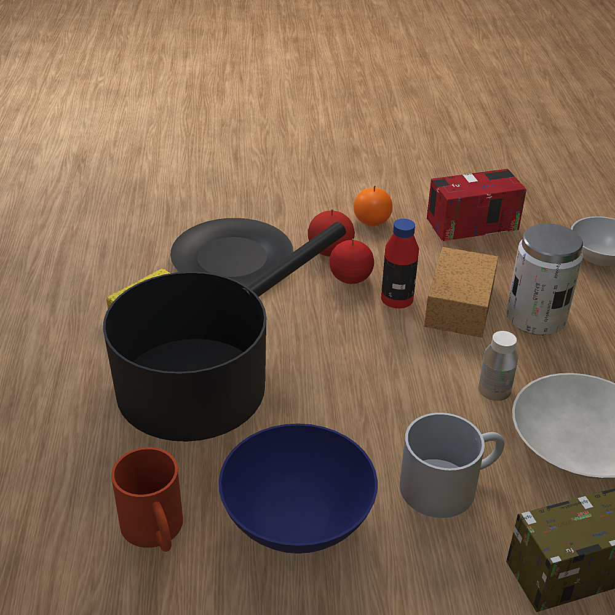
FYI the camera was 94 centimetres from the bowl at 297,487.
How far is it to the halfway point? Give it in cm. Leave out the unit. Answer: 47
